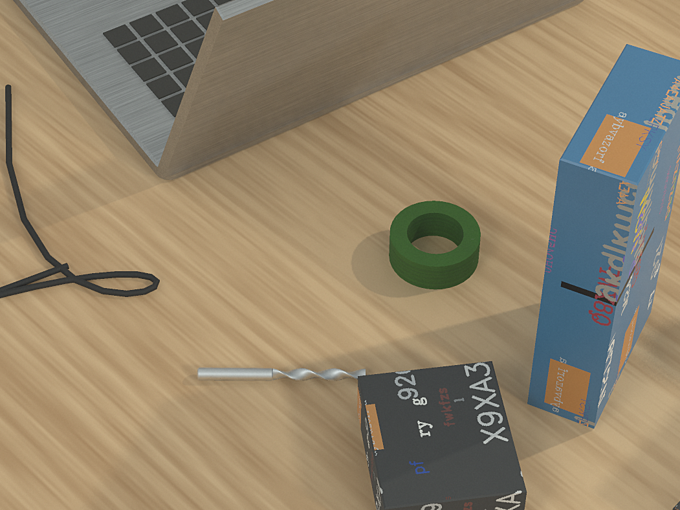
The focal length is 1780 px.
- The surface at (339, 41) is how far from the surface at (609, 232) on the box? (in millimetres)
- 232 millimeters
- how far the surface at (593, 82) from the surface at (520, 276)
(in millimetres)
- 174 millimeters
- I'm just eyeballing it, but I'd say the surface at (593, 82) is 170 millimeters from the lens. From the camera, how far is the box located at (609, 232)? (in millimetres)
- 828 millimeters
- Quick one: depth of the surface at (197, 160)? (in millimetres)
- 1049 millimeters
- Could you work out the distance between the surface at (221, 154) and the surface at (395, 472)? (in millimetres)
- 270 millimeters
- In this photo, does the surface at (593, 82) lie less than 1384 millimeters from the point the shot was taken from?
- yep
